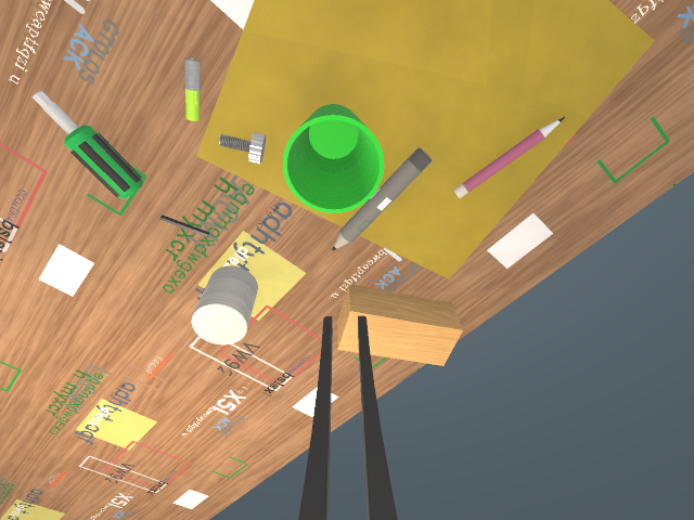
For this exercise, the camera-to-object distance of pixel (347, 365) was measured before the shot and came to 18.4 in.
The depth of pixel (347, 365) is 18.4 in.
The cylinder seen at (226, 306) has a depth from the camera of 13.3 in.
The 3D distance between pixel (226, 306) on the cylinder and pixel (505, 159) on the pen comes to 10.4 in.
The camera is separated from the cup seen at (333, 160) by 12.7 in.
